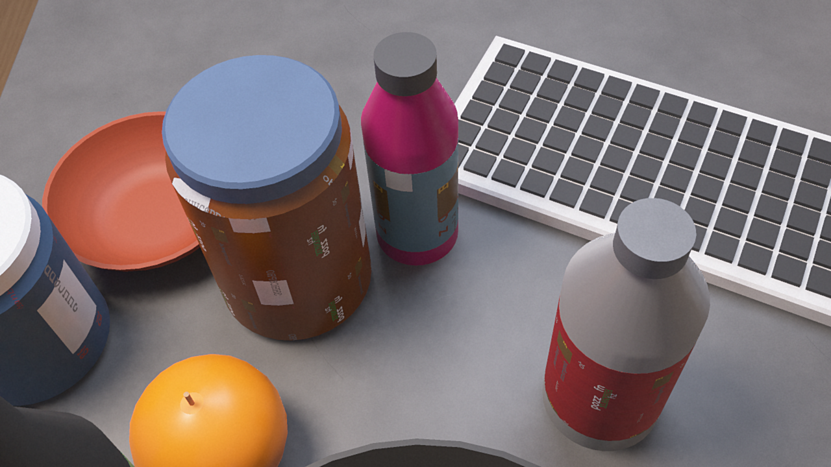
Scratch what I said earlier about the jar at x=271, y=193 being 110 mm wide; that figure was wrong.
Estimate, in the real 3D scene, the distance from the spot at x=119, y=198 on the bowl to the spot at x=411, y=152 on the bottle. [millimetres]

222 mm

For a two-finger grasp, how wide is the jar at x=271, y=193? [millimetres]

85 mm

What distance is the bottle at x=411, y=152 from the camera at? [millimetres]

433 mm

